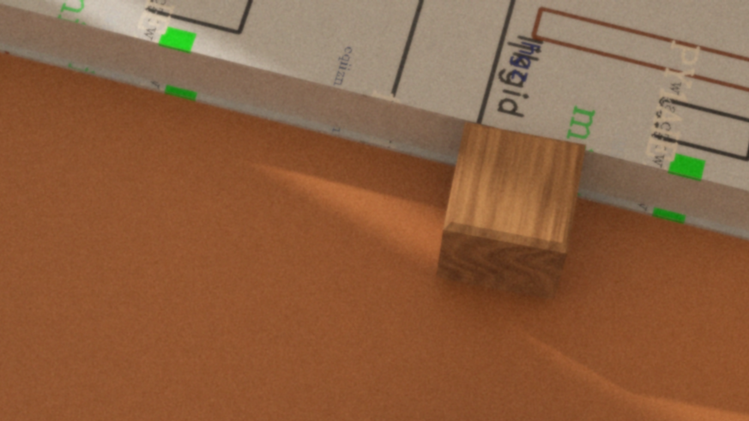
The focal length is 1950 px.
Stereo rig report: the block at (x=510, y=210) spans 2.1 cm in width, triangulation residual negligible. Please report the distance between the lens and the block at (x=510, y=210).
32.9 cm
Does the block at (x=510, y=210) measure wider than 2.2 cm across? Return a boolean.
false
